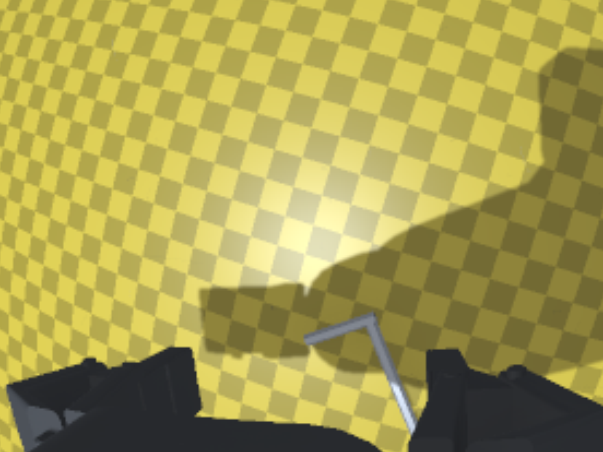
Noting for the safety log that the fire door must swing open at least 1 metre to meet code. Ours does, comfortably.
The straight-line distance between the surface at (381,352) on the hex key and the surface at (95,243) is 0.142 metres.
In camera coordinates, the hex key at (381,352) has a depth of 0.184 metres.
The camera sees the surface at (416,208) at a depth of 0.182 metres.
